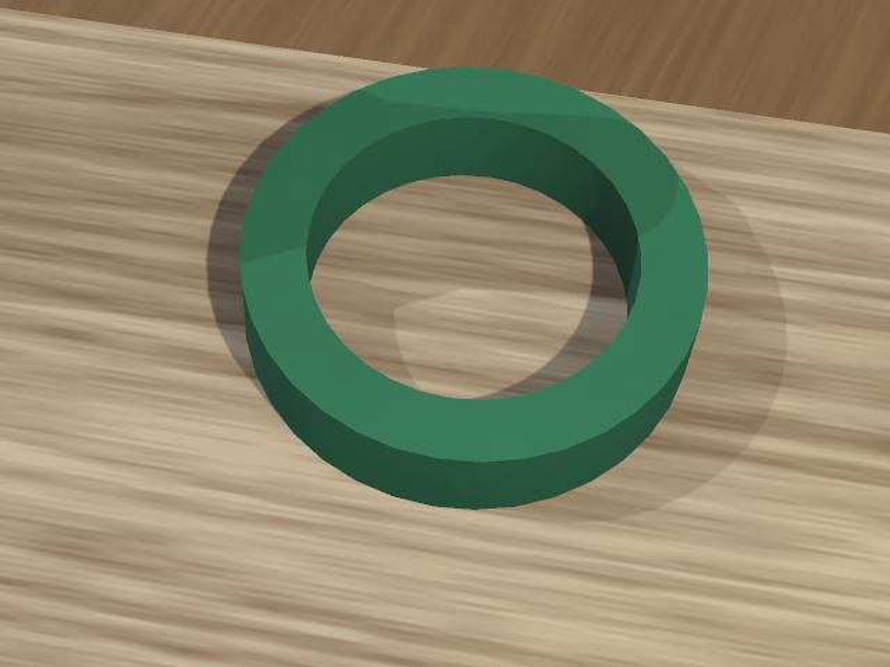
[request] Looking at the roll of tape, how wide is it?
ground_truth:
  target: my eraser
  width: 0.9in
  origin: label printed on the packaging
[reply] 4.1in
